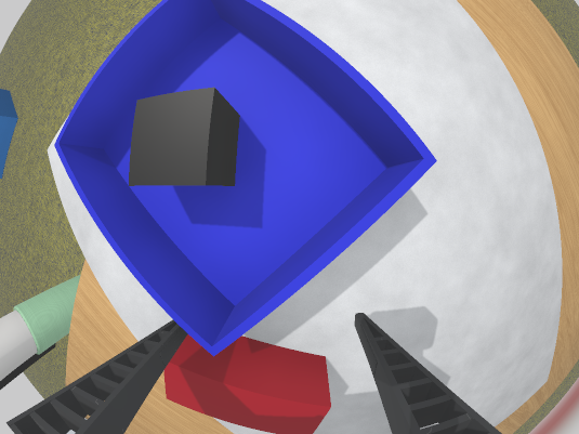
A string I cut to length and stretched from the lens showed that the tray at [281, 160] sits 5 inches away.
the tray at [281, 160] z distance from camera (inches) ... 5
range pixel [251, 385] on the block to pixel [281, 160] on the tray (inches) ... 5
